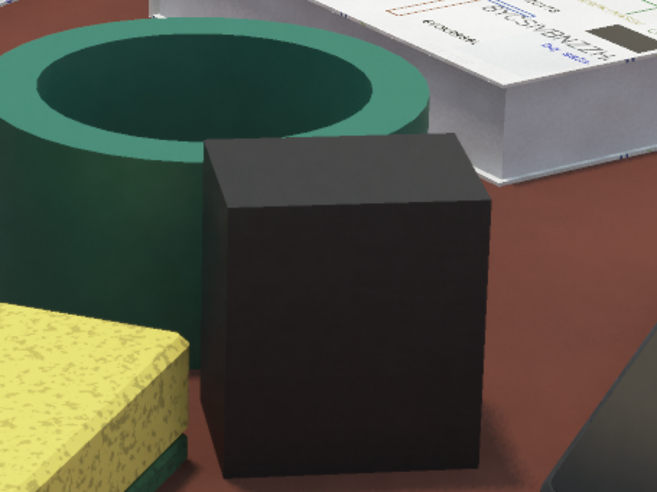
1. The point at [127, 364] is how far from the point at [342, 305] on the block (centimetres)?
4.5 centimetres
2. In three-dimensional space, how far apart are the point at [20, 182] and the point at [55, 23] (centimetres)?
22.7 centimetres
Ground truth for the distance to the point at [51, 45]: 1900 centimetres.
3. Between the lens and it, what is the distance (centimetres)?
That 1900 centimetres doesn't fit this picture. I'd estimate 81.4 centimetres.
